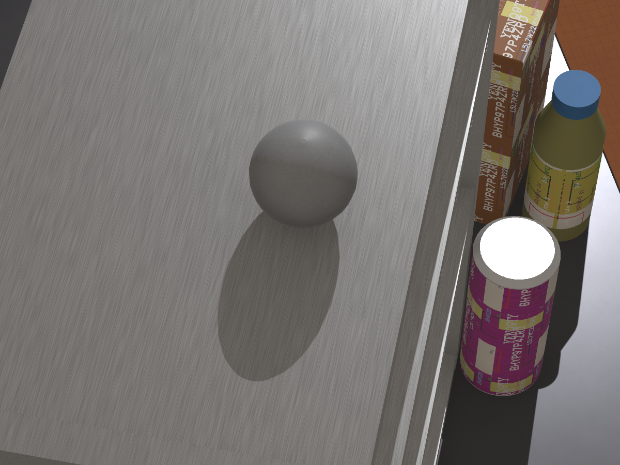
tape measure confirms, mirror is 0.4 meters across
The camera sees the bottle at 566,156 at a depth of 1.441 meters.
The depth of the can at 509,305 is 1.358 meters.
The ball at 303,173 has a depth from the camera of 0.804 meters.
